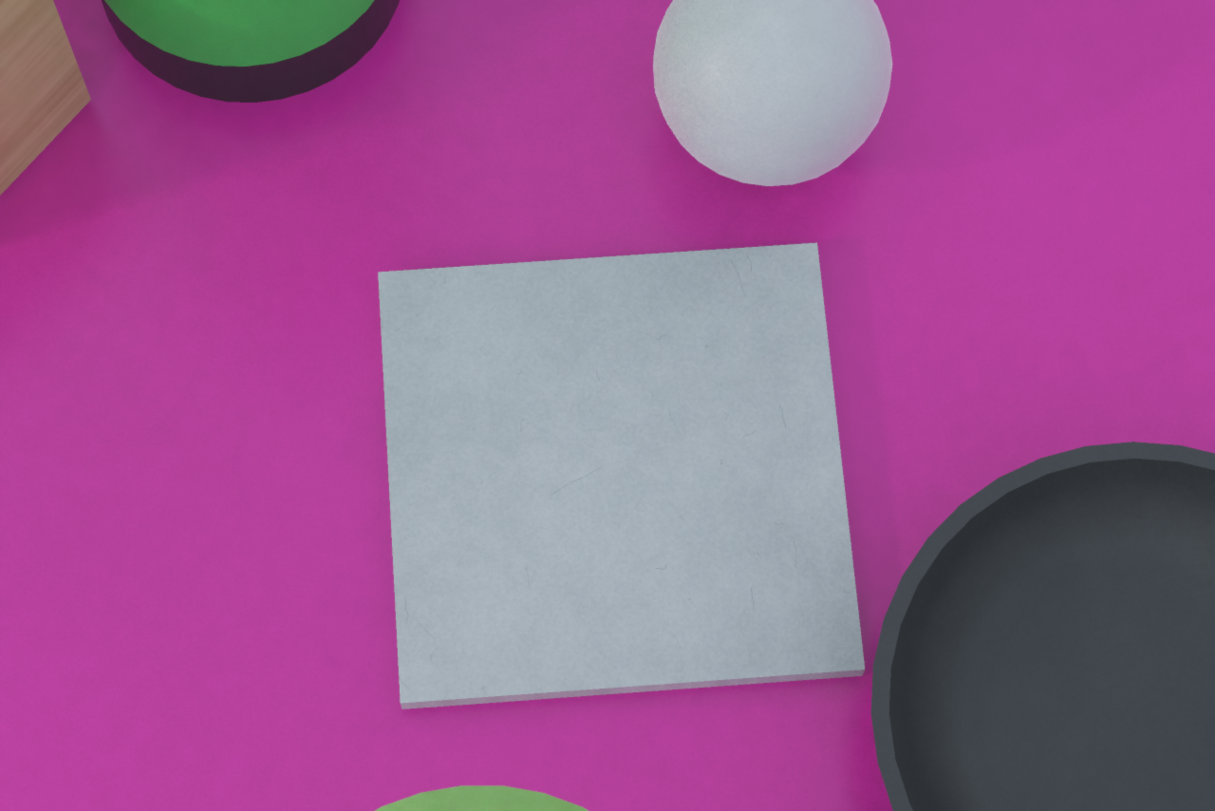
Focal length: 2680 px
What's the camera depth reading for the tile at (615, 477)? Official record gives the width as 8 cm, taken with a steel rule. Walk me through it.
Real size = 8.0 cm (from the question)
Opposite edges: (390, 490), (840, 458)
Size in pixels = √((840 − 390)² + (490 − 458)²) = 451 px
Depth = focal length × real size / size in pixels = 2680 × 8.0 / 451 = 47.5 cm
